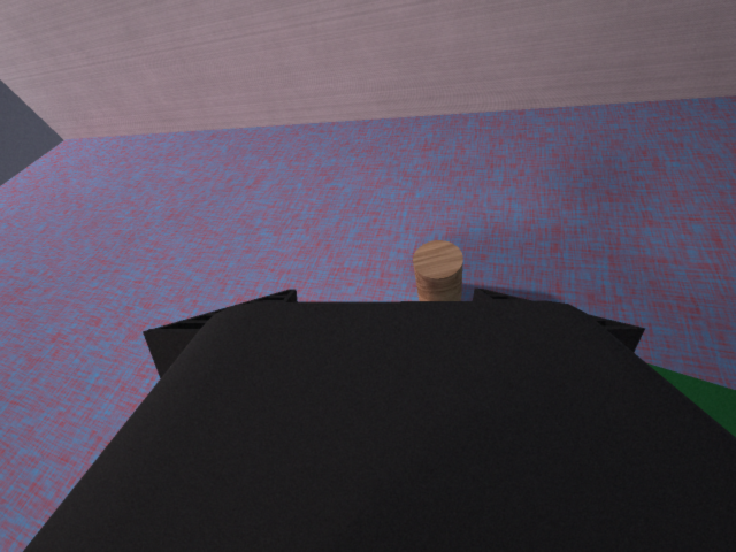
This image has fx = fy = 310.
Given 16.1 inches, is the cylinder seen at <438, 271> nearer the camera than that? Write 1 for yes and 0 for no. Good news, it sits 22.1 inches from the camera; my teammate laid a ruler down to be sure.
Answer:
0
